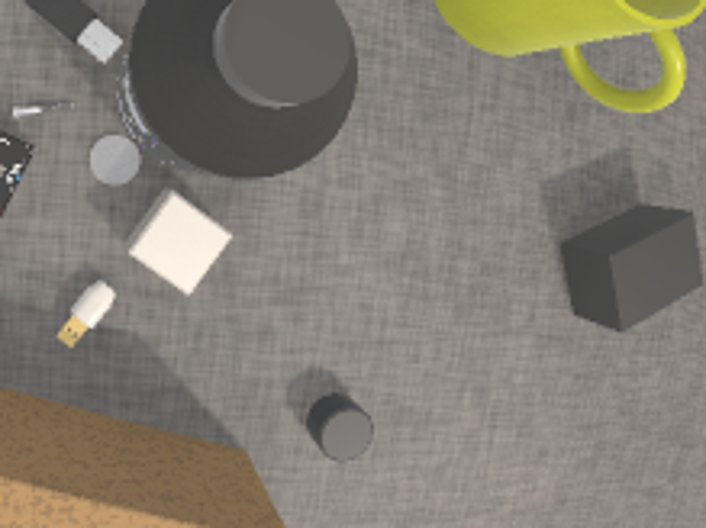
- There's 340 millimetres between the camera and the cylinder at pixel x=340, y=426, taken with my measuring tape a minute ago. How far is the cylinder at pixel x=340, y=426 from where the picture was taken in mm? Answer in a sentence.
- That's 340 millimetres.
